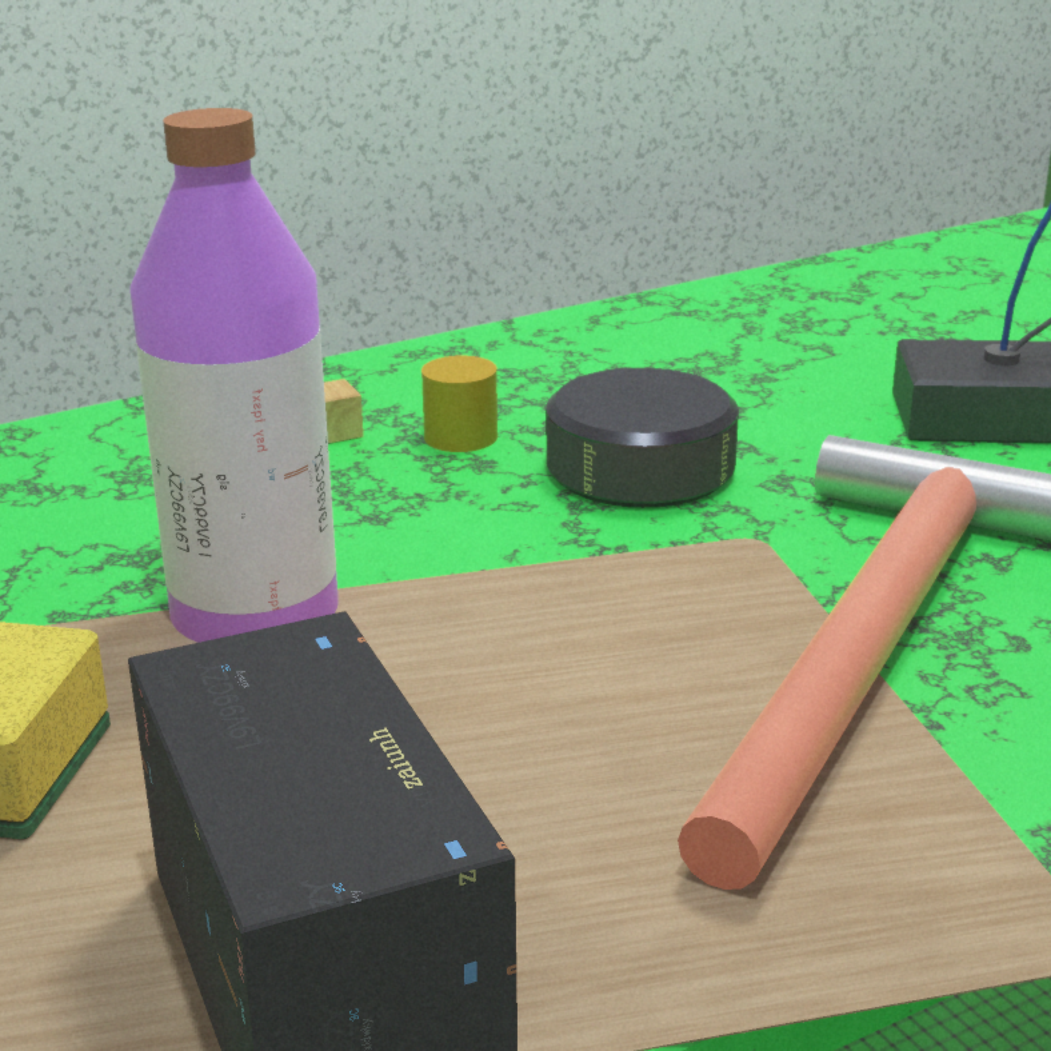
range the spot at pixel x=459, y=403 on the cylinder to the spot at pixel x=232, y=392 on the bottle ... 20.6 cm
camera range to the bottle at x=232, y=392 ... 55.2 cm
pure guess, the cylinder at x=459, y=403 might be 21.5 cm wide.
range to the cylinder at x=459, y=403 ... 74.2 cm
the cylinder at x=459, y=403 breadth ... 3.4 cm
